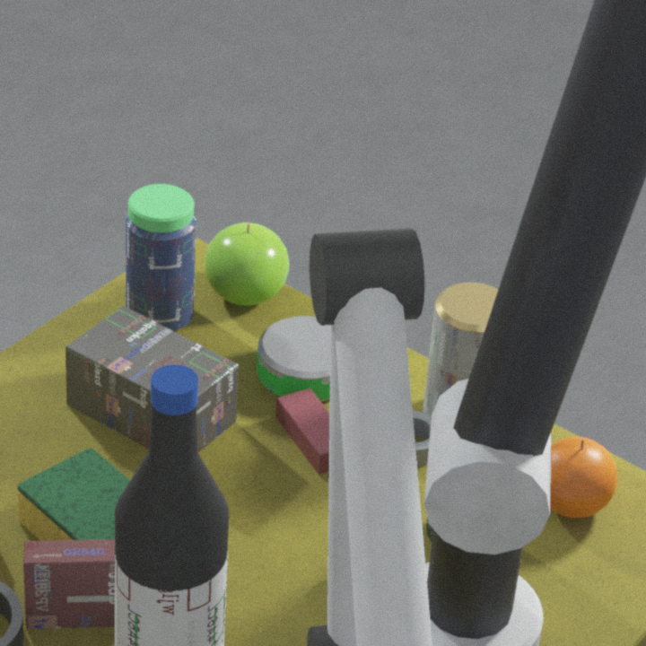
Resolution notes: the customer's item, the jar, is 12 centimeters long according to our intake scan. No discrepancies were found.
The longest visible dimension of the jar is 12 centimeters.
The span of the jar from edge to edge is 6 centimeters.
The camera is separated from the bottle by 130 centimeters.
